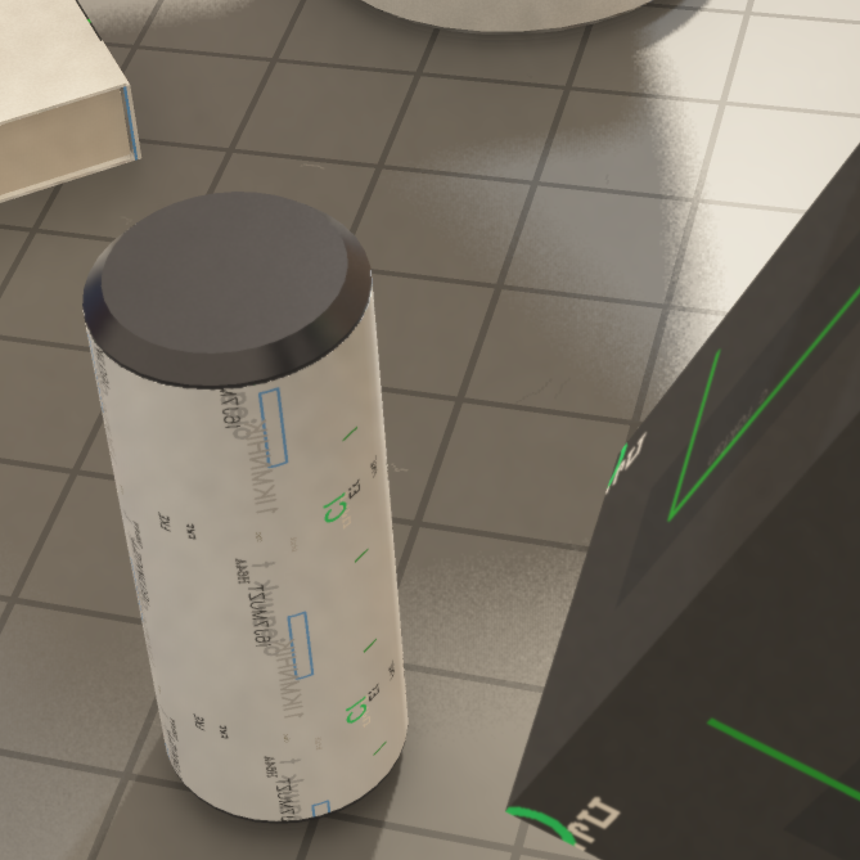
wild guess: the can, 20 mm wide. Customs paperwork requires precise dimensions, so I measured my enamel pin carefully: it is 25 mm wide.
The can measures 51 mm across.
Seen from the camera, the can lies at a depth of 453 mm.
